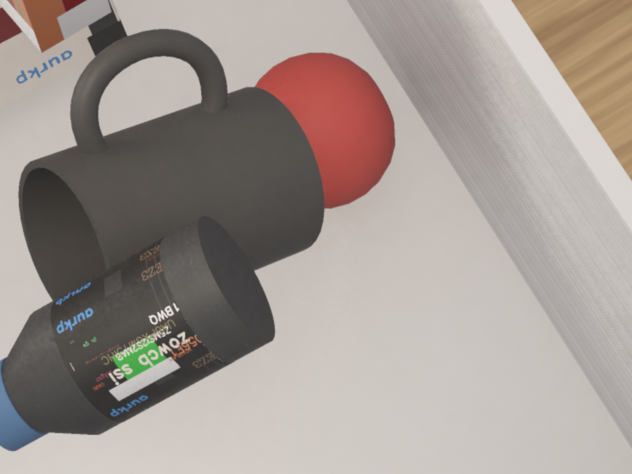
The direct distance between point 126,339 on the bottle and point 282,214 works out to 0.101 m.
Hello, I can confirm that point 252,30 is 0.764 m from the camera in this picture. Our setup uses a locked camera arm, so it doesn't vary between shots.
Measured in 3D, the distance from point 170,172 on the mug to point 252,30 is 0.155 m.
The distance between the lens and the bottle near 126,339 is 0.572 m.
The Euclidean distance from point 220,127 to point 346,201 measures 0.082 m.
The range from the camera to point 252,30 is 0.764 m.
